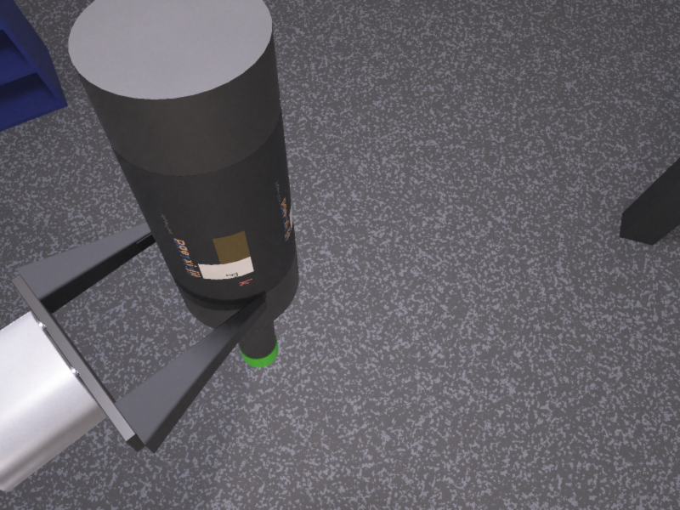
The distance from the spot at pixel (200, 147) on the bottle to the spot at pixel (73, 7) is 175 cm.
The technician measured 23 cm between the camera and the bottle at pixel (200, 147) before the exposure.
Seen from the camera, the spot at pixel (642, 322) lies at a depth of 137 cm.
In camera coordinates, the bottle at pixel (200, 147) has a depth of 23 cm.
